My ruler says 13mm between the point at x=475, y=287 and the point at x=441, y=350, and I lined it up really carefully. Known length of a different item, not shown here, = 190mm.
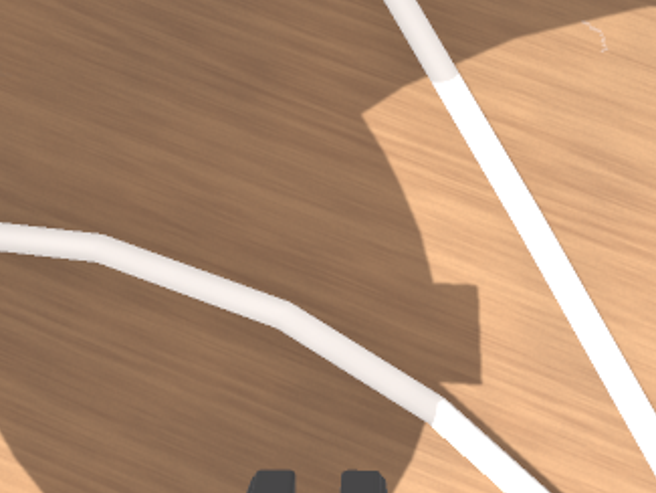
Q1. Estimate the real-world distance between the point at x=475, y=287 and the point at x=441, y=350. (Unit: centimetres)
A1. 1.3 cm

